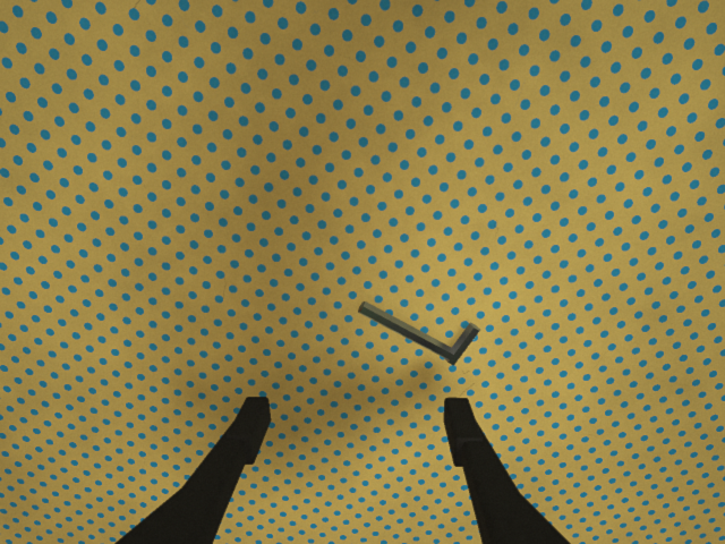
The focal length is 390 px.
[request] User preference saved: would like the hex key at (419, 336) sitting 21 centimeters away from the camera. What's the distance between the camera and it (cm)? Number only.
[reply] 17
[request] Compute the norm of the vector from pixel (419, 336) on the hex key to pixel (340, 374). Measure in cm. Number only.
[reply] 4
